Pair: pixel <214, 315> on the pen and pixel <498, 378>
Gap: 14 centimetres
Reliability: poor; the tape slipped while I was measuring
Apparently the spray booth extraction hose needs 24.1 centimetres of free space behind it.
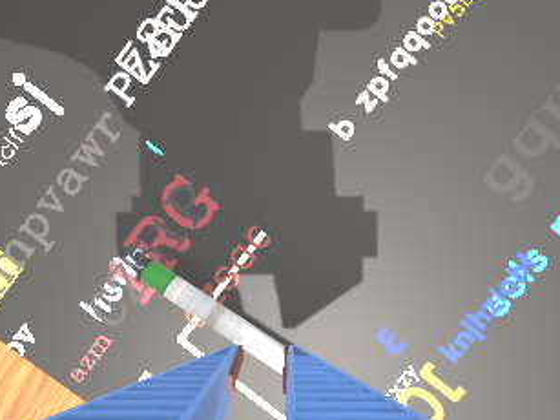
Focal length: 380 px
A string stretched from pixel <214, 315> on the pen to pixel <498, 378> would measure 11.8 centimetres.
